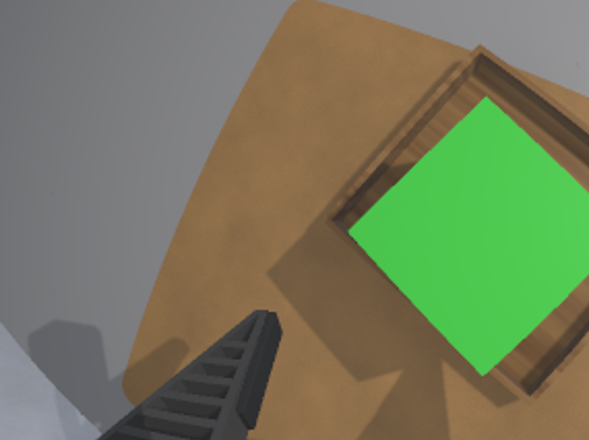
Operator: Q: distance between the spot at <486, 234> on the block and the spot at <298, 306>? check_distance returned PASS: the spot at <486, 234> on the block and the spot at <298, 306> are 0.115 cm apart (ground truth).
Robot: About 0.115 m, going by the photo. Is 0.115 cm a typo?
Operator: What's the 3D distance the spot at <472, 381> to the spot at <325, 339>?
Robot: 0.071 m
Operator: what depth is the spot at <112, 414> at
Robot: 0.273 m
